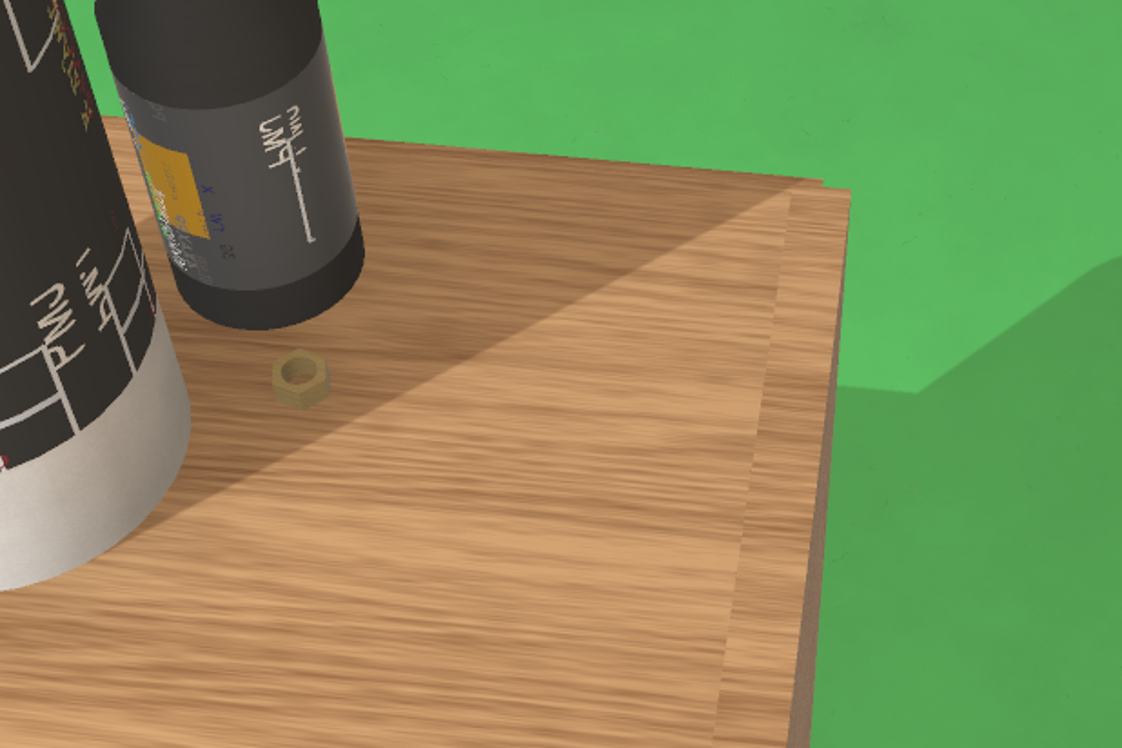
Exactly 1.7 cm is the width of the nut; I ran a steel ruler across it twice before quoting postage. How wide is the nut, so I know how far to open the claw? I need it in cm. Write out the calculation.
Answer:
True size = 1.7 cm (given)
No estimate is needed, so the answer is 1.7 cm.
